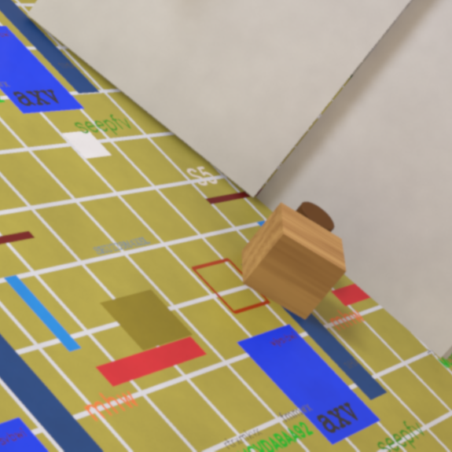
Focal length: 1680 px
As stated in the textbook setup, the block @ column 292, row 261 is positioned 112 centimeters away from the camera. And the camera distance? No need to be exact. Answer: 112 centimeters
